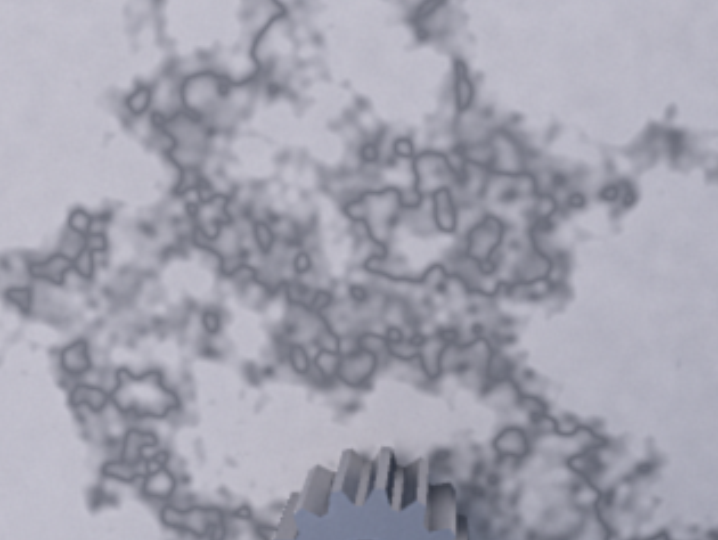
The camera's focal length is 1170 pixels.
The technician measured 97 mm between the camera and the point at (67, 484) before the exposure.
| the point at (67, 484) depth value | 97 mm. |
